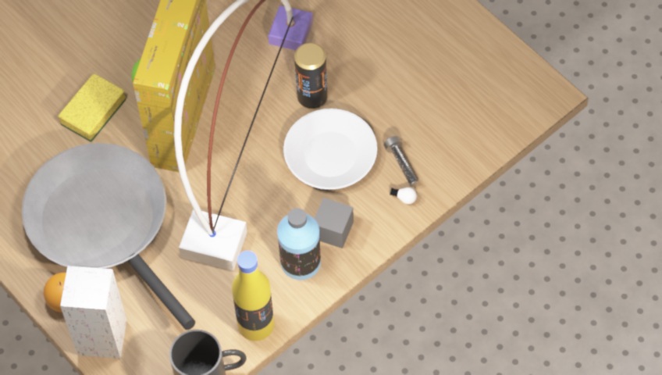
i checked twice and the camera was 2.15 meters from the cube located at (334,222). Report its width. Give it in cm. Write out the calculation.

Depth ≈ 215.0 cm (given)
Endpoints: (315, 217), (349, 228)
Apparent span = sqrt((349 - 315)^2 + (228 - 217)^2) = 36 px
Focal length ≈ 1790 px
Real span = depth * apparent span / focal length = 215.0 * 36 / 1790 = 4.3 cm
